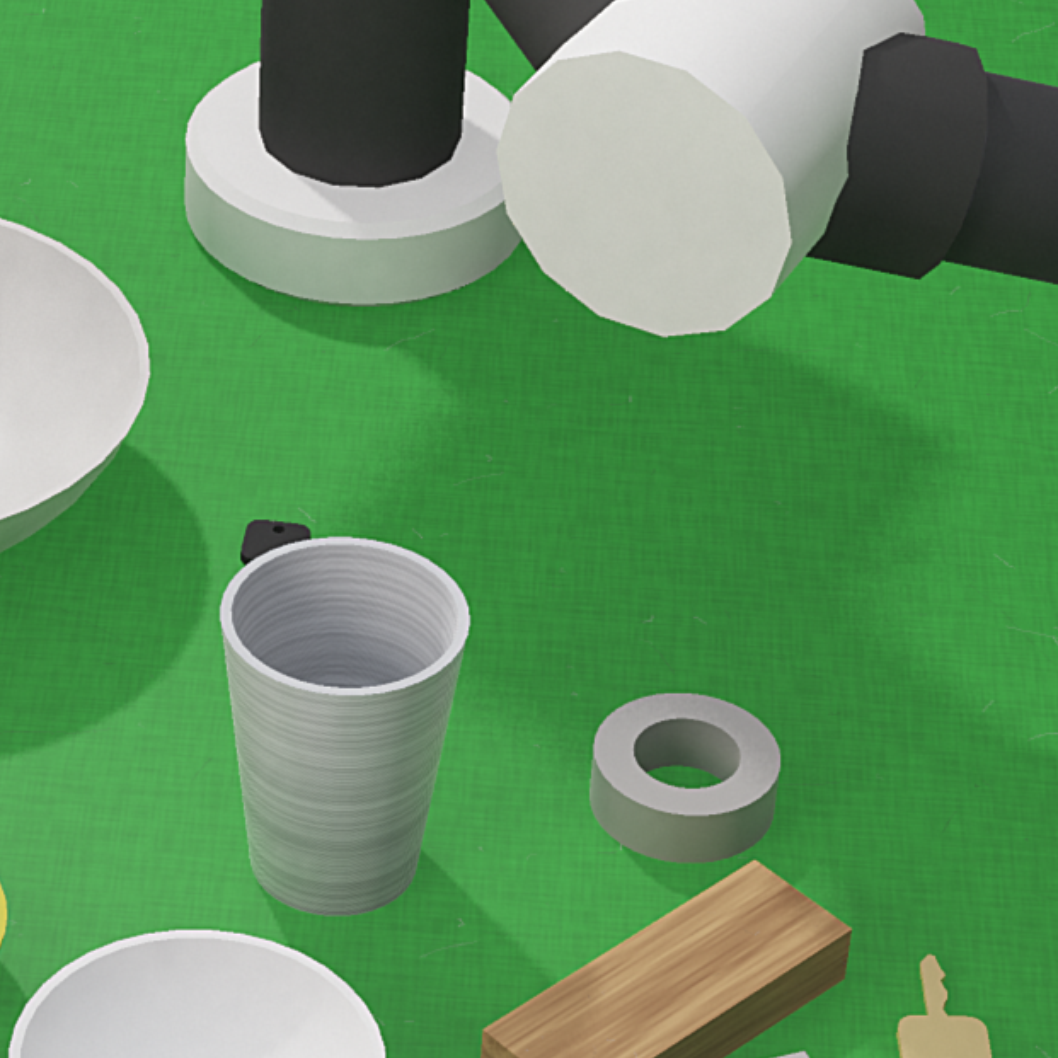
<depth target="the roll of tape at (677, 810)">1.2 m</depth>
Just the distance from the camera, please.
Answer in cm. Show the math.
Depth: about 120.0 cm (from the question)
There's nothing to calculate: the depth is 120.0 cm.
